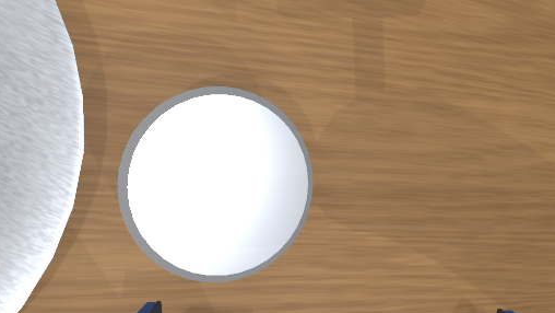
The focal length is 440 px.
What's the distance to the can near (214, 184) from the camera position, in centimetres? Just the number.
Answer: 18.6
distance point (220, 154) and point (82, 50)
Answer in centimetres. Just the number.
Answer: 8.2
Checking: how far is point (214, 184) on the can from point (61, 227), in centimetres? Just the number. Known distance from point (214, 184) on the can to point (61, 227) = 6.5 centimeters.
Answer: 6.5
